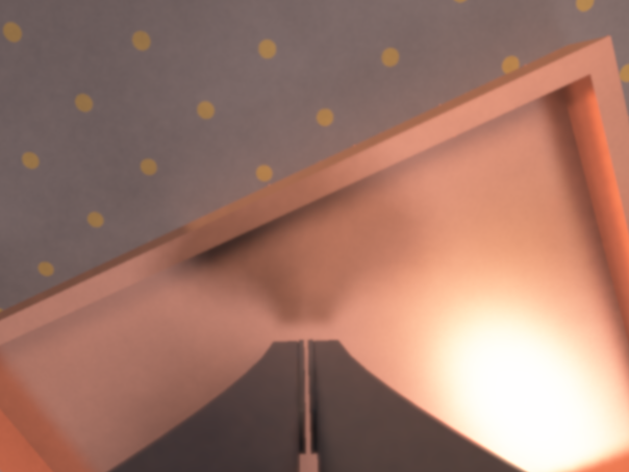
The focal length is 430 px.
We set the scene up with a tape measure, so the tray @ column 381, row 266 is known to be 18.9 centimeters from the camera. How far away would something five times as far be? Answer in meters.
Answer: That would be 0.945 metres.
